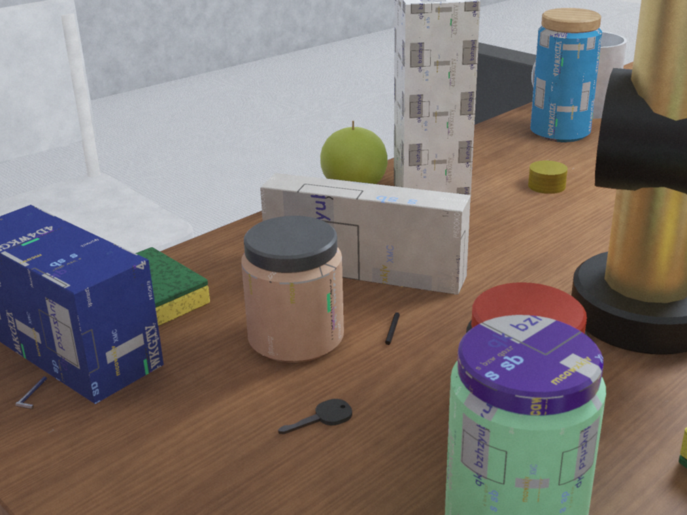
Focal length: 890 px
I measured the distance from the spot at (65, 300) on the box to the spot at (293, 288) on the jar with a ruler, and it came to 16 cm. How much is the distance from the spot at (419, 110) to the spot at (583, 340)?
45.8 cm
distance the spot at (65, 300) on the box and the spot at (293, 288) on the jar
16 cm
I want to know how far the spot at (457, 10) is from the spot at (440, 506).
48.8 cm
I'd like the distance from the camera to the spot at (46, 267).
63.9 cm
